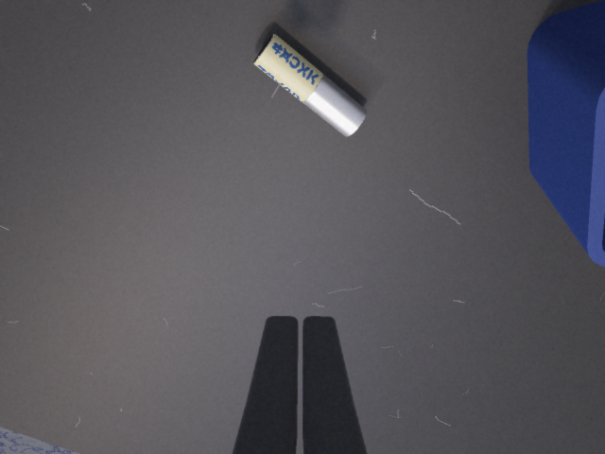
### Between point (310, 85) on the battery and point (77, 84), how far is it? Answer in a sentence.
My estimate is 11 centimetres.

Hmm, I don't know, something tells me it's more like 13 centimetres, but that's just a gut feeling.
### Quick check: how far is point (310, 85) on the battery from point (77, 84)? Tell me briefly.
Just about 11 centimetres.

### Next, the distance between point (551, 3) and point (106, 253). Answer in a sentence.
I get 24 centimetres.

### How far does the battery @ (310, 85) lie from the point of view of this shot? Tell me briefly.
Roughly 19 centimetres.

